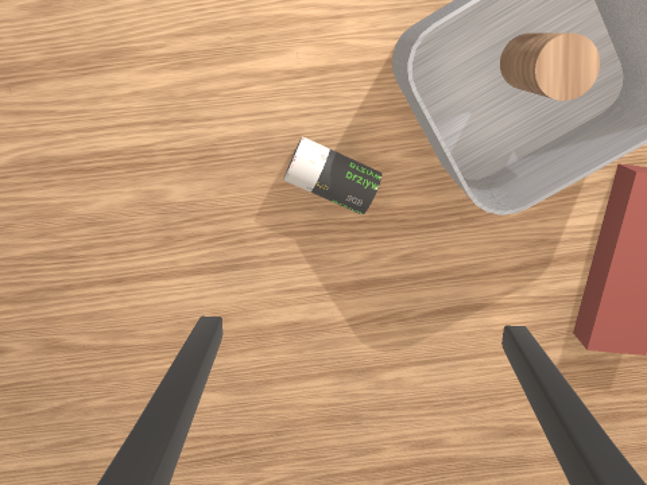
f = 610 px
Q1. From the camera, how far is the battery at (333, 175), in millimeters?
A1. It's roughly 406 mm from the lens.

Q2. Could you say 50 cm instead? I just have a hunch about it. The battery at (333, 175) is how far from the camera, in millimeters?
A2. Somewhere near 406 mm.

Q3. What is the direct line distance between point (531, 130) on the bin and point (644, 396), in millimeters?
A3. It's about 254 mm.

